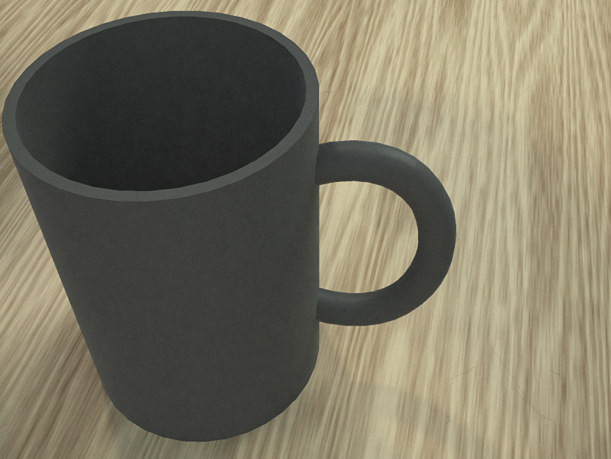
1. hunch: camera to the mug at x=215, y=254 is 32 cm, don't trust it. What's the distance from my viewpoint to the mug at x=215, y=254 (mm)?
~162mm
